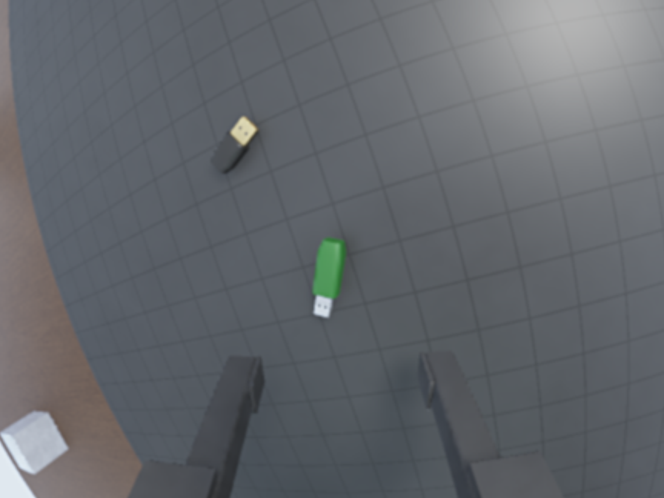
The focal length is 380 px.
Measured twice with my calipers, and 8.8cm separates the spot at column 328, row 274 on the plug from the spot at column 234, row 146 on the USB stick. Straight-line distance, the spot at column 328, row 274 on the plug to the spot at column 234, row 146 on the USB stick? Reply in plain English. Measured point to point, the spot at column 328, row 274 on the plug and the spot at column 234, row 146 on the USB stick are 8.8cm apart.
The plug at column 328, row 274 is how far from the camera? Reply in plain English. The z-distance from the camera to the plug at column 328, row 274 is 19.8cm.
